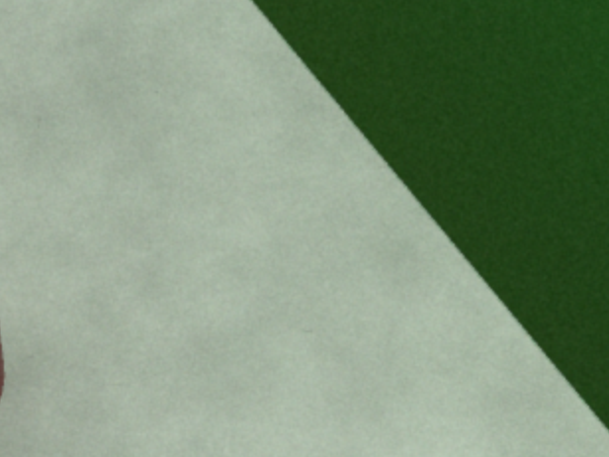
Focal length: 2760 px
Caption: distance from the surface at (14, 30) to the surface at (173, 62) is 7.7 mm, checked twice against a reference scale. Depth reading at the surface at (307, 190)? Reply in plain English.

123.1 centimeters or so.

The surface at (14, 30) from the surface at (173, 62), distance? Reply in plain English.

7.7 mm can't be right. It looks like about 7.7 centimeters.

